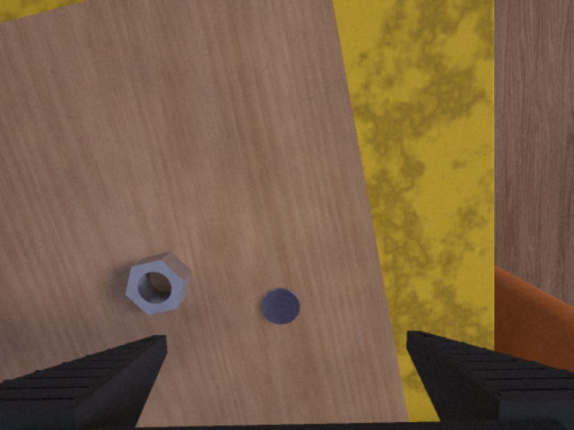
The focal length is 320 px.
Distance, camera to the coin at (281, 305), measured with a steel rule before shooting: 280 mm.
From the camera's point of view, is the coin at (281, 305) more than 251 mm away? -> yep
